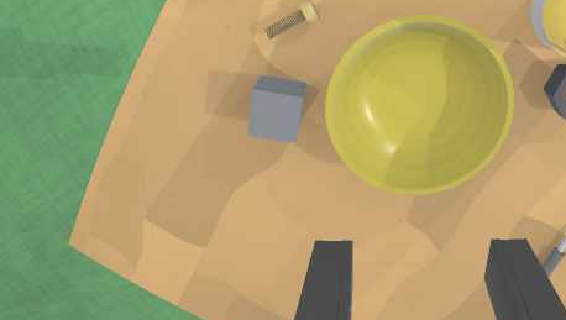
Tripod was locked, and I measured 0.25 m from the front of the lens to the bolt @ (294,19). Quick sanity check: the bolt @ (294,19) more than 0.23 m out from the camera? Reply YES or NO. YES
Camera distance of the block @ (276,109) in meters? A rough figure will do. 0.26 m
